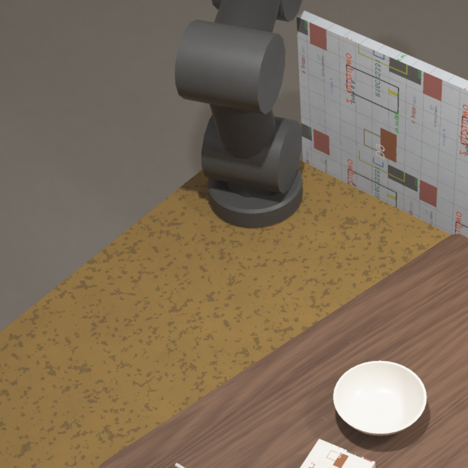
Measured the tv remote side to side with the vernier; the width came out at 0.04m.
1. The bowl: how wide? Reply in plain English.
0.11m
